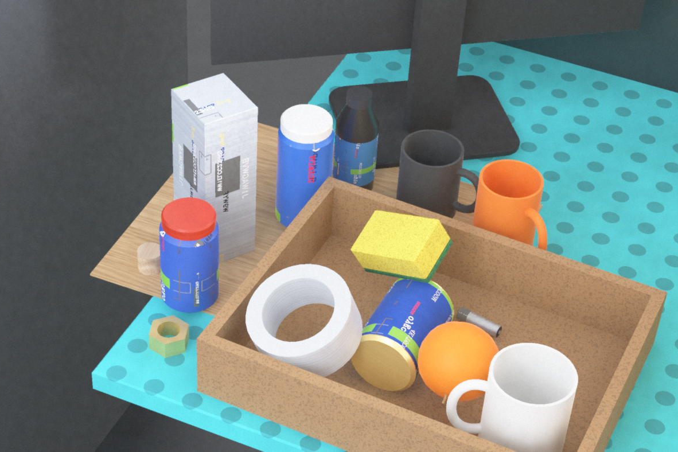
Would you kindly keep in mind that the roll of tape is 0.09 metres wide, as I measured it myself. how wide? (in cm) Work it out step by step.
Actual size = 9.0 cm (as stated)
Answer: 9.0 cm
